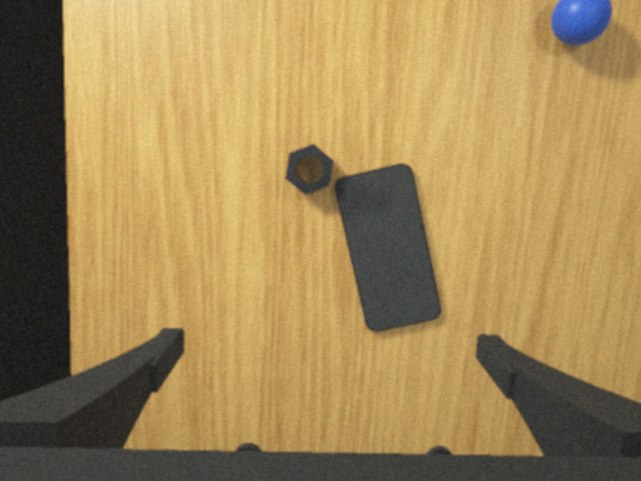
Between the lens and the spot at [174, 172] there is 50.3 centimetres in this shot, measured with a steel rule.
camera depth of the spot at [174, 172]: 50.3 centimetres
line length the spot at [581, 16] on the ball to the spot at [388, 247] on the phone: 27.9 centimetres
